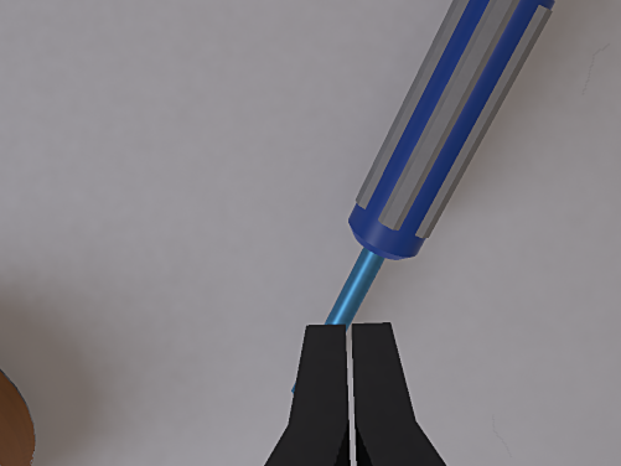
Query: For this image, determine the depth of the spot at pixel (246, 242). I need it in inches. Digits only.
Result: 8.1
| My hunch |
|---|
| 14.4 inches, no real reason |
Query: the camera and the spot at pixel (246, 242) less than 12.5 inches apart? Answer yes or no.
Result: Yes
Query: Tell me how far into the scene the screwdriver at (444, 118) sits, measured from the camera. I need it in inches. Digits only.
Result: 6.7
